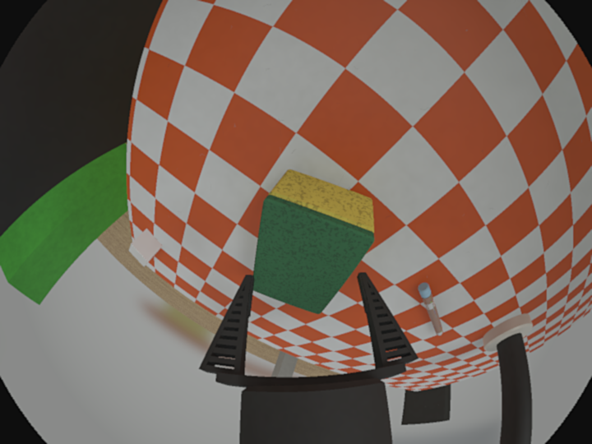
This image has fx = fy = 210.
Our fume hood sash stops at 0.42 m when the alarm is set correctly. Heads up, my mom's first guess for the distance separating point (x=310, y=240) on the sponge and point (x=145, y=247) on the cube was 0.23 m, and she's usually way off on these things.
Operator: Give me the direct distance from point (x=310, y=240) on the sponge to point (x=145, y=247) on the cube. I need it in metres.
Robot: roughly 0.238 m
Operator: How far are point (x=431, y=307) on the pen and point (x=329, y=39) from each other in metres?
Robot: Just about 0.227 m.
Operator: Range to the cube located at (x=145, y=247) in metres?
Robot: Around 0.222 m.
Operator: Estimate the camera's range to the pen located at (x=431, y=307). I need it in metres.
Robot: That's 0.16 m.
